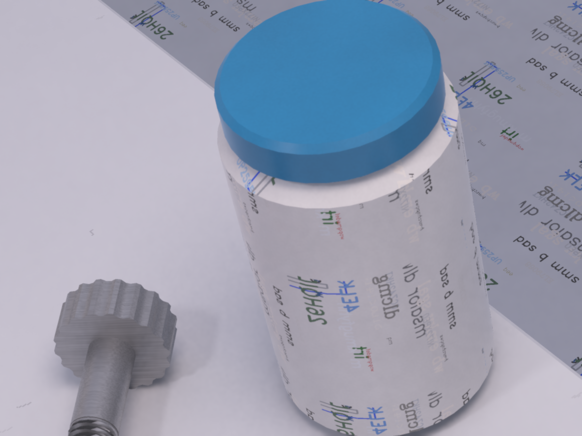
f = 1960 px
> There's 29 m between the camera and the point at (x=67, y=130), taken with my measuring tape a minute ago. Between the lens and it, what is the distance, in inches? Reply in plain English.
29 m can't be right. It looks like about 29.2 inches.
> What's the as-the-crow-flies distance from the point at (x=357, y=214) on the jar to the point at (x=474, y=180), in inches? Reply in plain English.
Roughly 56.8 inches.
